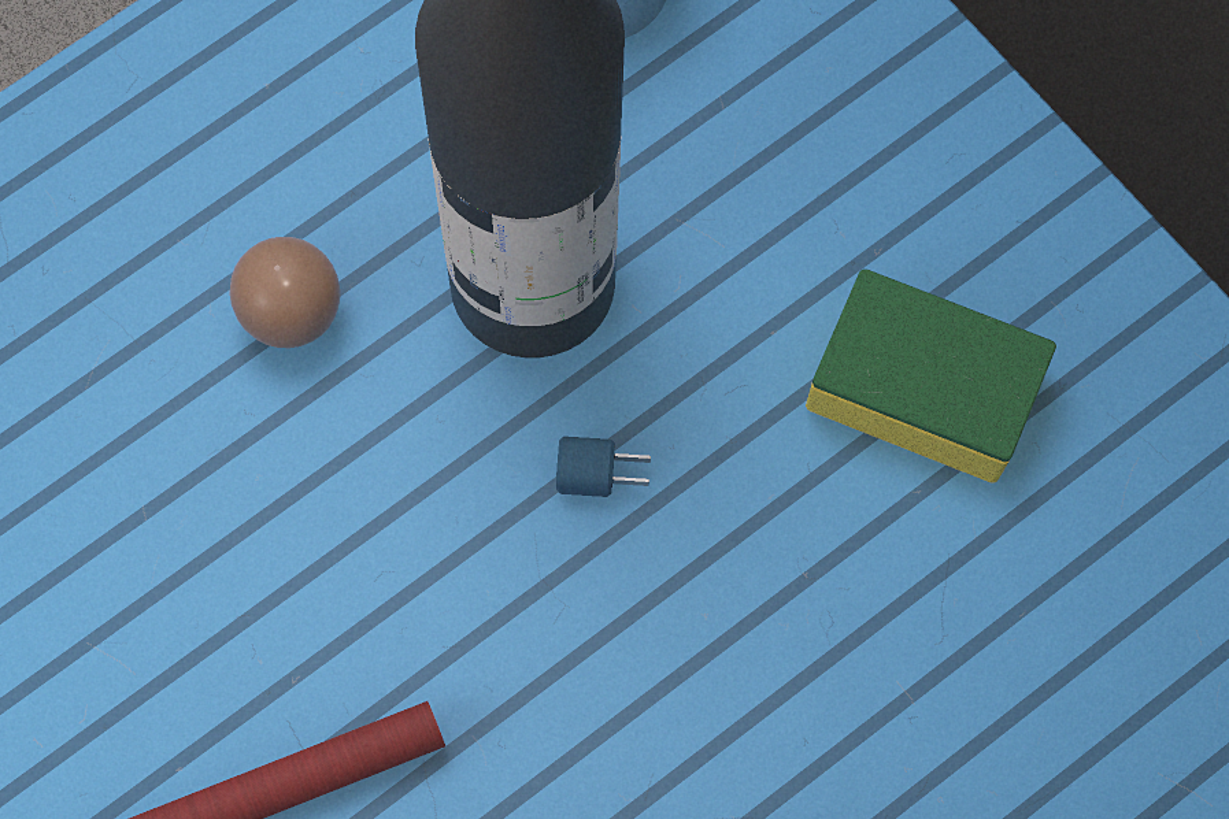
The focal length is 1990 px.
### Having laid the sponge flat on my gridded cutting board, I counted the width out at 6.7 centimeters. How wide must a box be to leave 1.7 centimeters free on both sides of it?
10.1 centimeters

